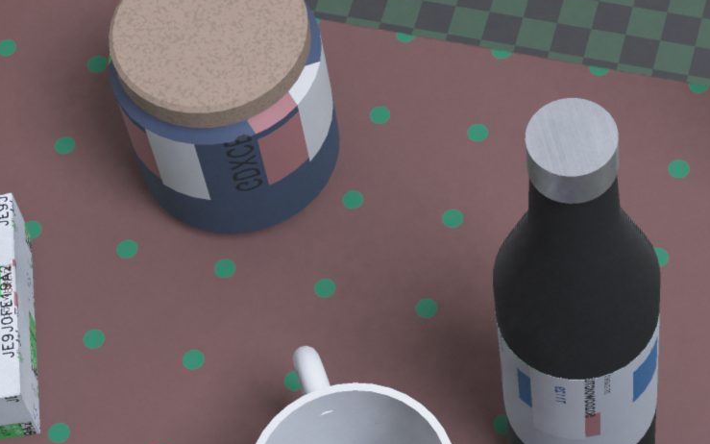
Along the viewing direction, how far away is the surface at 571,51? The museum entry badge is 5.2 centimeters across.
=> Roughly 176.2 centimeters from the viewpoint.
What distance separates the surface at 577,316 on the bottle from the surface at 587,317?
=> Around 0.3 centimeters, point to point.
